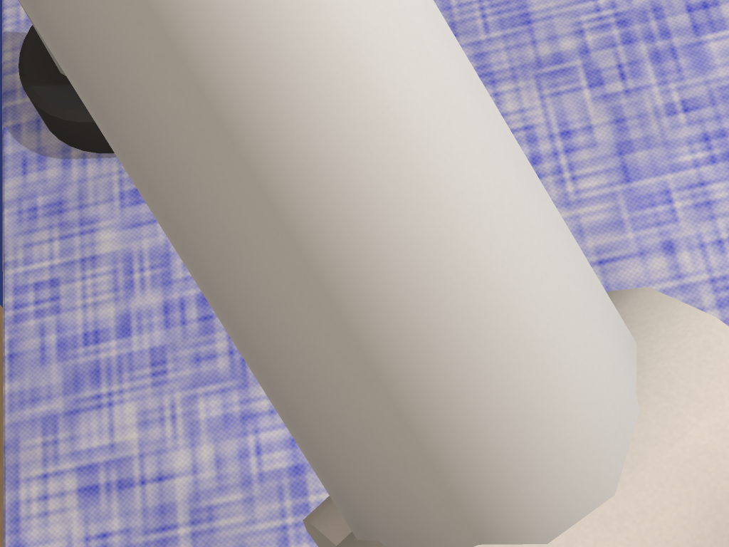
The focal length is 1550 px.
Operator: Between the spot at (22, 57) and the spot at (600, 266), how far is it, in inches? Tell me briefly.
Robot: They're about 12.6in apart.
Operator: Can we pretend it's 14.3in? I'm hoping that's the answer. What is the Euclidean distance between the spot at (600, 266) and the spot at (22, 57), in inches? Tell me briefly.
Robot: 12.6in or so.
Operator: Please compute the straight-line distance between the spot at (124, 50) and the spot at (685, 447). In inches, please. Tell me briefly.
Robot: I'd say 3.9in.
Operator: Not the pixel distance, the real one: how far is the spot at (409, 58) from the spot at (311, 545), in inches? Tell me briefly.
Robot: Somewhere around 18.5in.
